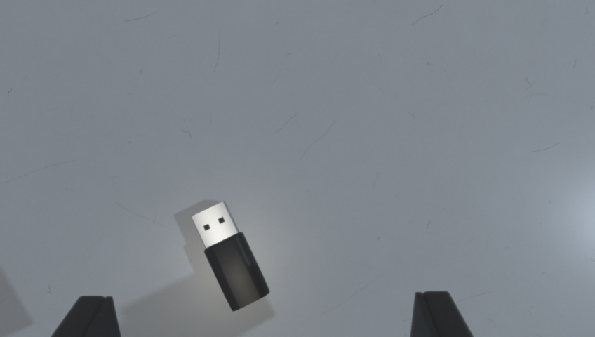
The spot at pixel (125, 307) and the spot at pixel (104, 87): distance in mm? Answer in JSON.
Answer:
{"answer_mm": 76}
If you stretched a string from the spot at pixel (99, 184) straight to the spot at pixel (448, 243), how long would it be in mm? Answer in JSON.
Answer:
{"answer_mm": 123}
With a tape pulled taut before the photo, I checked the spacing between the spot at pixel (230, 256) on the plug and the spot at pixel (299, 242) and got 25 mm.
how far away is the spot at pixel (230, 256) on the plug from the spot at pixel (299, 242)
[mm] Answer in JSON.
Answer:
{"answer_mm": 25}
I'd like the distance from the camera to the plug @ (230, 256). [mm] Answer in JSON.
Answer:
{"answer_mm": 150}
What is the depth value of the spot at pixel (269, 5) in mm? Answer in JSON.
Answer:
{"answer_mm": 167}
